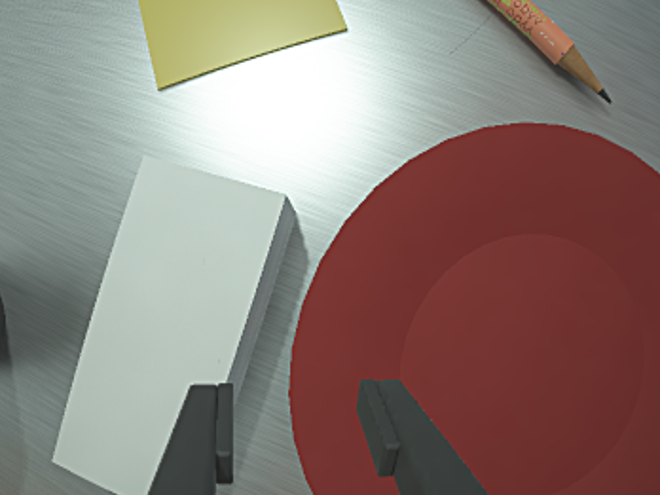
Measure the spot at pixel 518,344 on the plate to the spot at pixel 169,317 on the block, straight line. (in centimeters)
Roughly 13.8 centimeters

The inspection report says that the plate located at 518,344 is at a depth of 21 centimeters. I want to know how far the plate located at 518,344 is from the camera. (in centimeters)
21 centimeters

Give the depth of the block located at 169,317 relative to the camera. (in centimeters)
Roughly 17.8 centimeters

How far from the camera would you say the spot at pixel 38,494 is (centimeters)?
Roughly 21.1 centimeters

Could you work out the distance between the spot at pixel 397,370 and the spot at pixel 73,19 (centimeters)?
Roughly 24.4 centimeters

